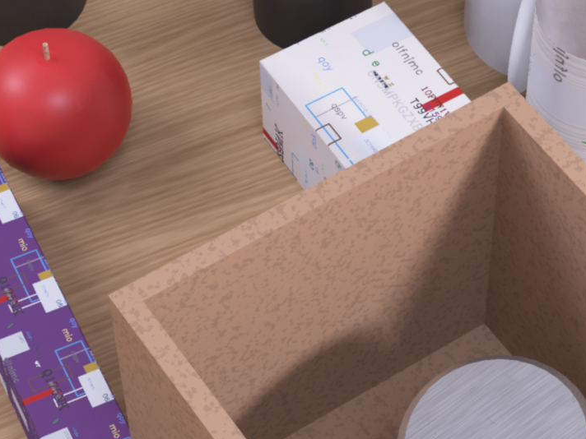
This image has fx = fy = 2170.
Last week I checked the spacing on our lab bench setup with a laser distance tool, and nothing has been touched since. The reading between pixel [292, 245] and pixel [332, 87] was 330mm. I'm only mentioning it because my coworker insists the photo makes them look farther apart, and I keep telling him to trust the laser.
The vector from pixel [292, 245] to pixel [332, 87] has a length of 330mm.
